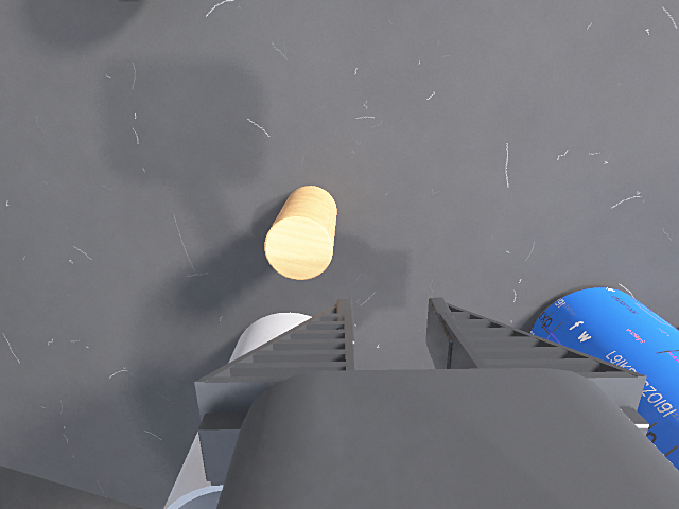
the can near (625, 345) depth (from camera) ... 6.9 inches.
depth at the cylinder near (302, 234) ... 6.2 inches.
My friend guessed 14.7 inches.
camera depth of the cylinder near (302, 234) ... 6.2 inches.
